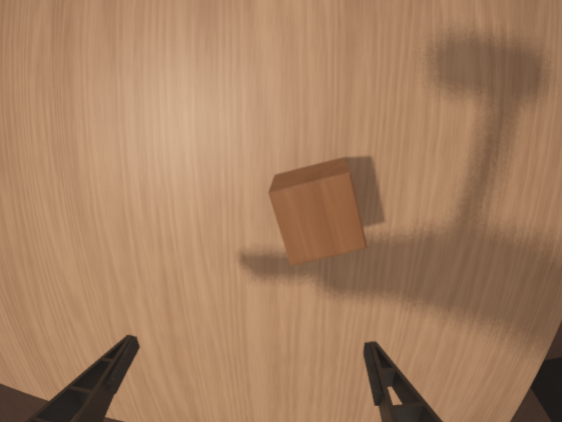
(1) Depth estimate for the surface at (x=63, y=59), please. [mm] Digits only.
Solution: 178
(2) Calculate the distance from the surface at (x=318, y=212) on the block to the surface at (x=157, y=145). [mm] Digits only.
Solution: 102
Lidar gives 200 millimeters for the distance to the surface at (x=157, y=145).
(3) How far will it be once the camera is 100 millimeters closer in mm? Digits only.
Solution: 100
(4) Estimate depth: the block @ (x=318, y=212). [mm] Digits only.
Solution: 165
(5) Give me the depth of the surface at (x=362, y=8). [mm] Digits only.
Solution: 168
